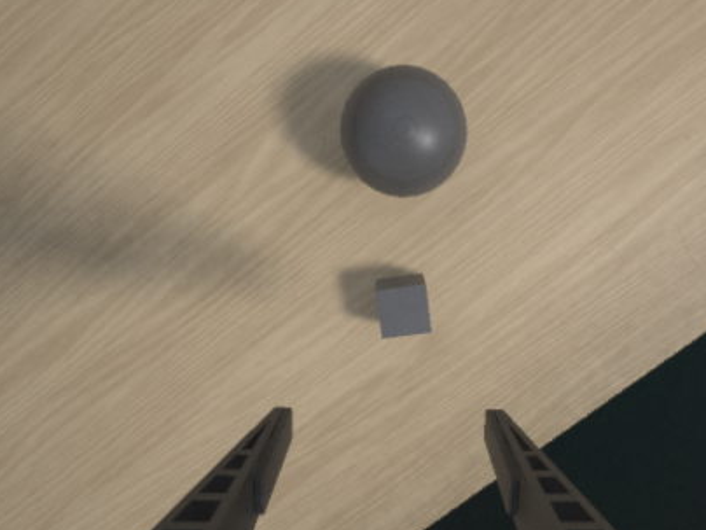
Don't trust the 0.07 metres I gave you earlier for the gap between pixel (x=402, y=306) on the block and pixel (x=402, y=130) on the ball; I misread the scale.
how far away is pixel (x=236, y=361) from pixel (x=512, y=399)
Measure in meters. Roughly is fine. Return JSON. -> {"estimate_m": 0.16}
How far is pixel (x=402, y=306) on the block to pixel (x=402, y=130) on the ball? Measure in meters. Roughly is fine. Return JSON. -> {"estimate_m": 0.09}
